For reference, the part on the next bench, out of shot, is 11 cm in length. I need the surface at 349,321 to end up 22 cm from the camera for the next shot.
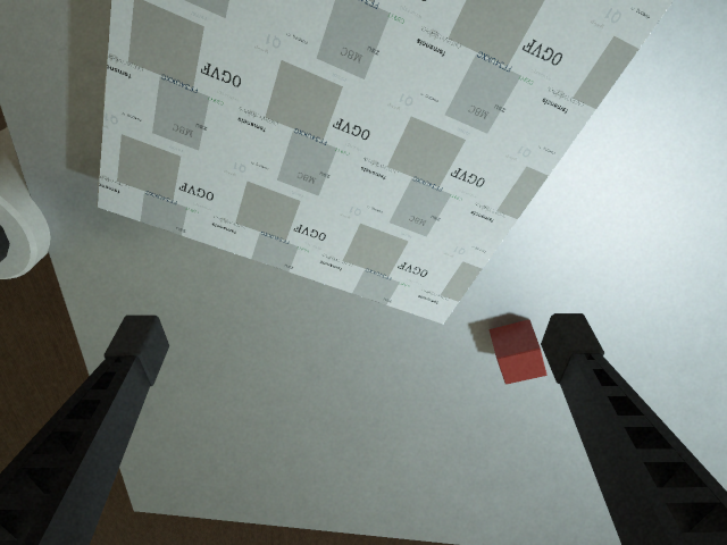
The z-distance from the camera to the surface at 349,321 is 39.9 cm.
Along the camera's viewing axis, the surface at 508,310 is 38.5 cm out.
